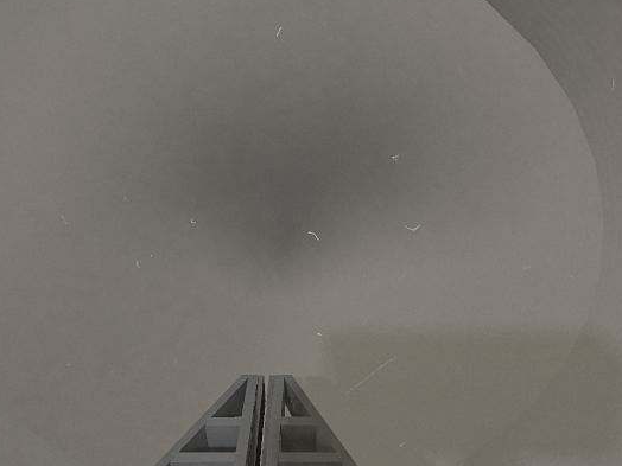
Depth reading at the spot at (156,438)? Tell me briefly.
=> About 6.4 inches from the camera.
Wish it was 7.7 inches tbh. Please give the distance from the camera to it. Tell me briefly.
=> Somewhere near 6.4 inches.
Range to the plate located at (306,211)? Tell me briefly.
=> About 4.9 inches.
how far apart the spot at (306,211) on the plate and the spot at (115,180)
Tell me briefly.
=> 1.6 inches or so.
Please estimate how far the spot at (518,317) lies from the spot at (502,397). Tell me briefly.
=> Roughly 1 inch in a straight line.
